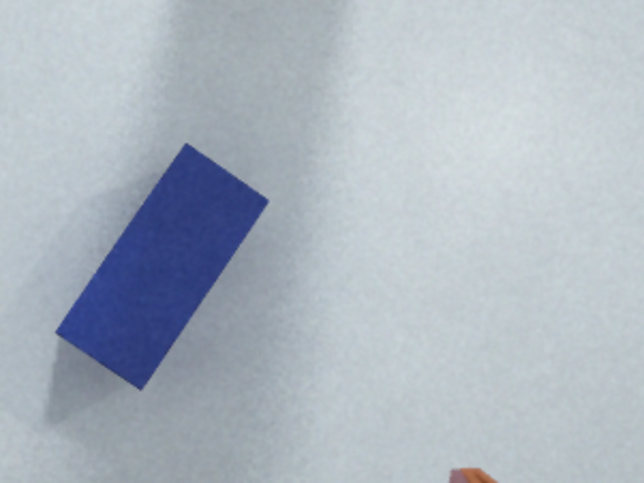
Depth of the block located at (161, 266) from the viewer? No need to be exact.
24 cm.
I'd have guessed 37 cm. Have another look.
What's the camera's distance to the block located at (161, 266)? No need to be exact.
24 cm.
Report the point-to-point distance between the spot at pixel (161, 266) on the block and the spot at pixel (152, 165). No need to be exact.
6 cm.
